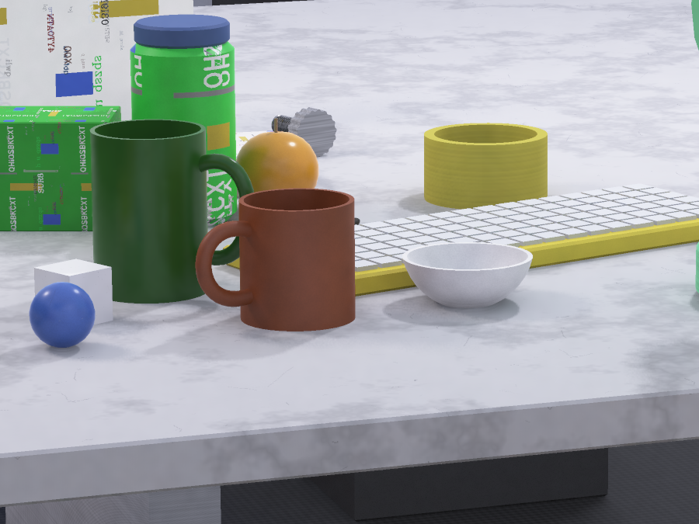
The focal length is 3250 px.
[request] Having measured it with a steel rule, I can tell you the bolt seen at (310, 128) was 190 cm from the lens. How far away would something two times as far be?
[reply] 380 cm
